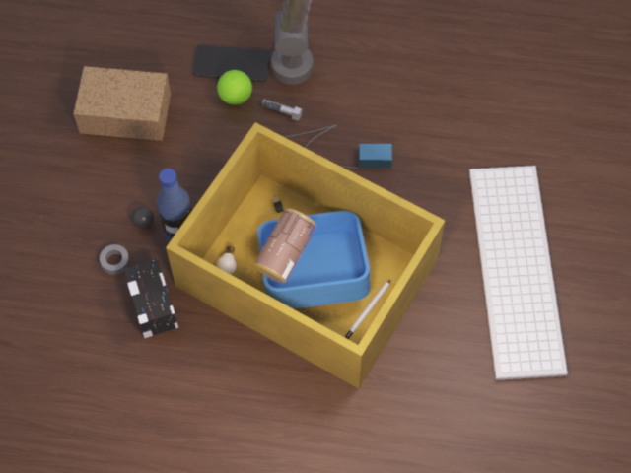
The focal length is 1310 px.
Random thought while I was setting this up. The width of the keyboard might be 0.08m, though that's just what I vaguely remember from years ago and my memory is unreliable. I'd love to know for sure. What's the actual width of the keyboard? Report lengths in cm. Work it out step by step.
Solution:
Distance ≈ 247.3 cm
Opposite edges: (483, 277), (550, 268)
Size in the image = √((550 − 483)² + (277 − 268)²) = 68 px
Physical size = distance × size in the image / focal length = 247.3 × 68 / 1310 = 12.8 cm
